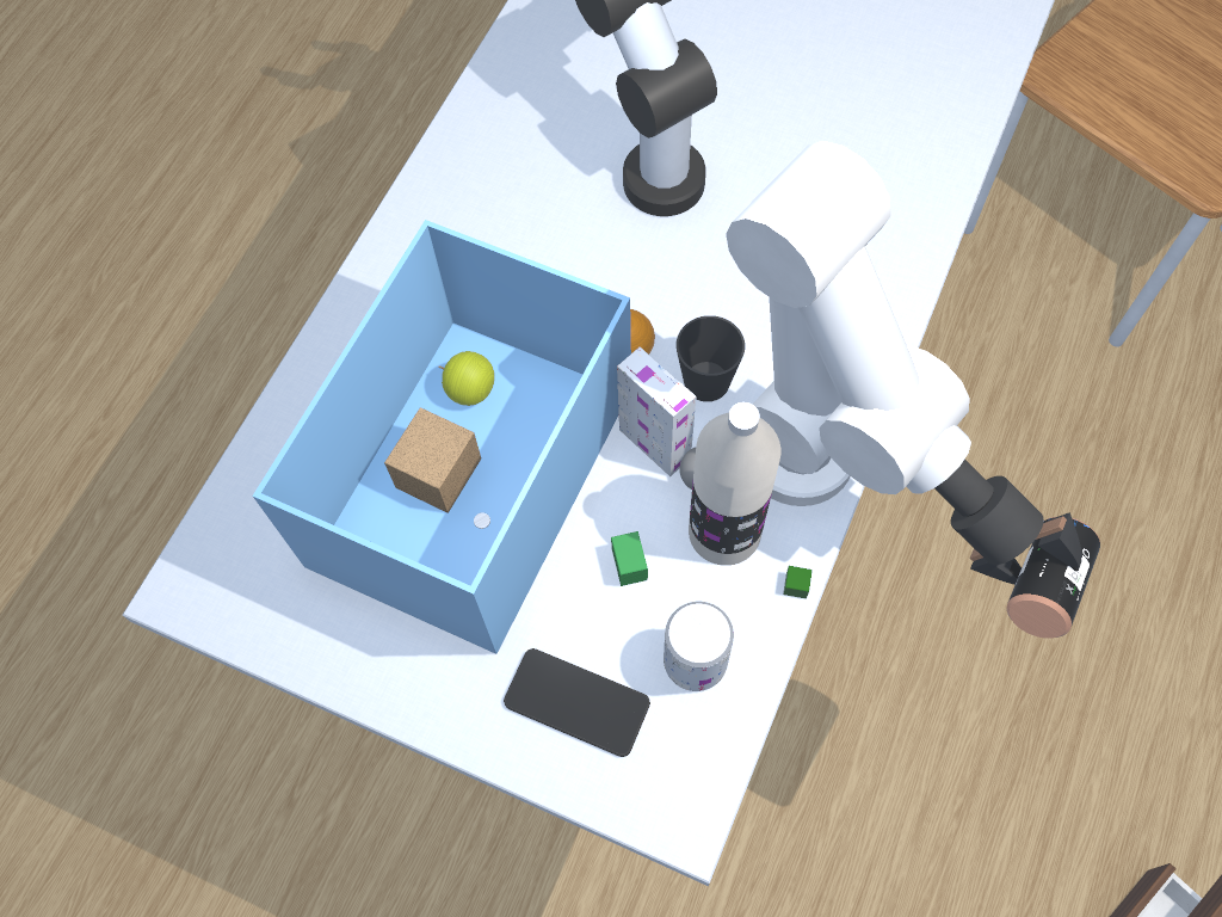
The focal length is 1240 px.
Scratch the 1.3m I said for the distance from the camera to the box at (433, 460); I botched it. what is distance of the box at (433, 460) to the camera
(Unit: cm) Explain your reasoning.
Real size ≈ 9.5 cm
Opposite edges: (400, 439), (467, 480)
Size in the image = √((467 - 400)² + (480 - 439)²) = 79 px
Depth = focal length · real size / size in the image = 1240 · 9.5 / 79 = 149.1 cm
